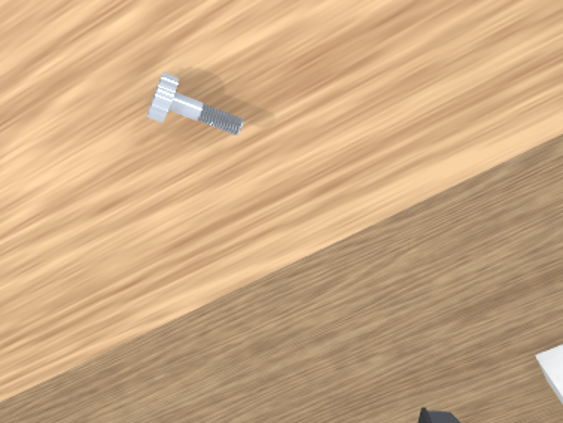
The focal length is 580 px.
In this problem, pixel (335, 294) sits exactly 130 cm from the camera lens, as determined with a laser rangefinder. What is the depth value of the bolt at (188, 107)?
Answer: That's 22 cm.
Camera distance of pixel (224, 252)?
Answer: 27.2 cm.
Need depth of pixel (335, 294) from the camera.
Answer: 130 cm from the camera.
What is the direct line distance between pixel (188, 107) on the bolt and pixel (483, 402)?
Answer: I get 147.4 cm.
